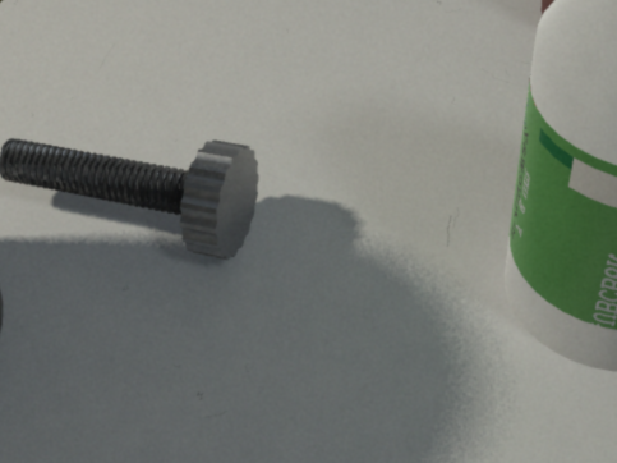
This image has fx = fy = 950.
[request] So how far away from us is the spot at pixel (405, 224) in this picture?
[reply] 24.5 cm.
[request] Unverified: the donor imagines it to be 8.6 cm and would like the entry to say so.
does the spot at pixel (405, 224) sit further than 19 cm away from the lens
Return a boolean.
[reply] True
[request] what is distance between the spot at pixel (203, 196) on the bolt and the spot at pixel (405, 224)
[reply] 5.5 cm.
